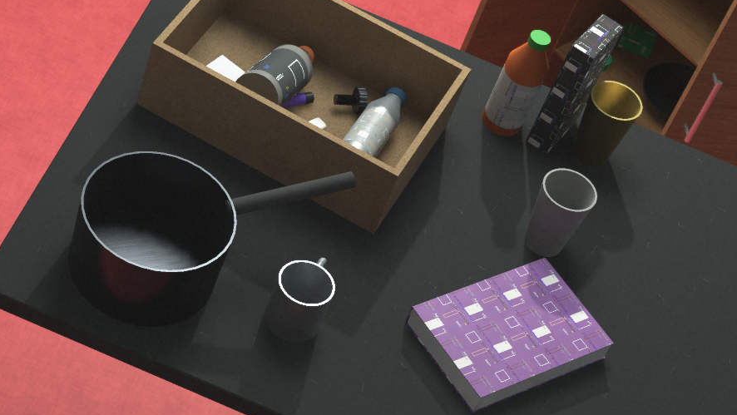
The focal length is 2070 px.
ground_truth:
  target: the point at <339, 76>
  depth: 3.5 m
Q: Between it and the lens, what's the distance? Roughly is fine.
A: 3.5 m
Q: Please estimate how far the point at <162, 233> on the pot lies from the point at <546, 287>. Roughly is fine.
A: approximately 0.6 m
